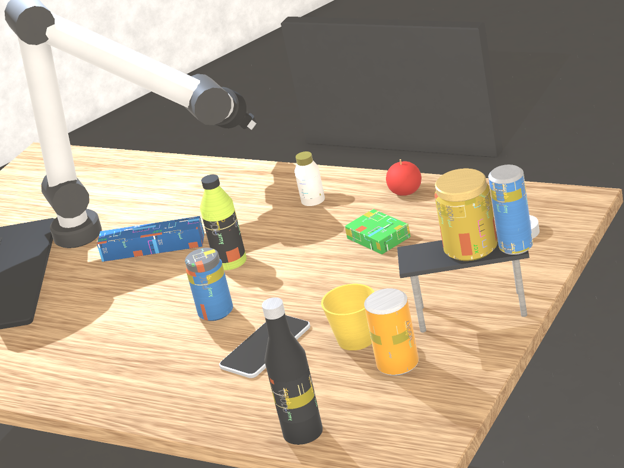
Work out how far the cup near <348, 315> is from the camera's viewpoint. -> Maybe 2.45 metres.
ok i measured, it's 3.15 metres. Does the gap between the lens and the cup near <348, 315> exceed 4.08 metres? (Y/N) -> N
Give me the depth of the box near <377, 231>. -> The depth is 3.53 metres.
